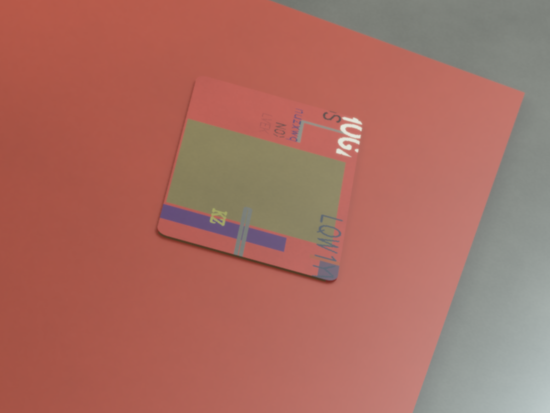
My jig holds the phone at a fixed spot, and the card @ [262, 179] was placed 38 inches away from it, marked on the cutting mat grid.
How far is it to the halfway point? 19 inches
